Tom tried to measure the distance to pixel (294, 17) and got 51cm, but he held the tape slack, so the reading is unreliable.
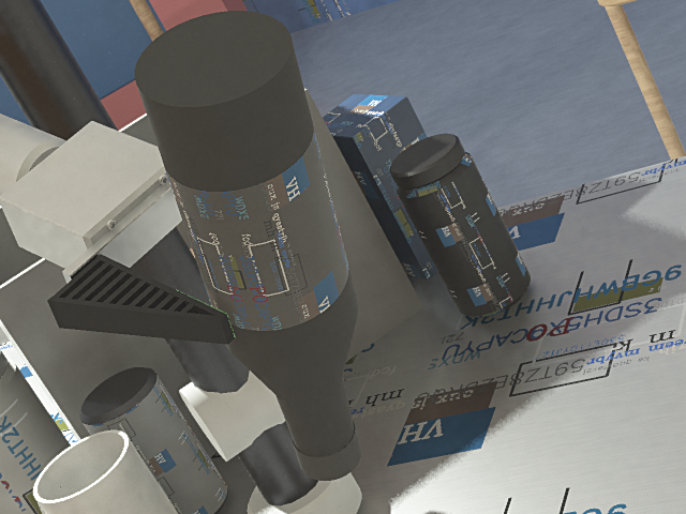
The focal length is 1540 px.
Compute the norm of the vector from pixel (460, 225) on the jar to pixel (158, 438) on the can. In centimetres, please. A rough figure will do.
Somewhere around 29cm.
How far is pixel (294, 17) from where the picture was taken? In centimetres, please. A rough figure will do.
Depth: 502cm.
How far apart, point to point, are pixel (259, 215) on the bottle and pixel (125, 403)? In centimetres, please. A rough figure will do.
Estimated: 57cm.
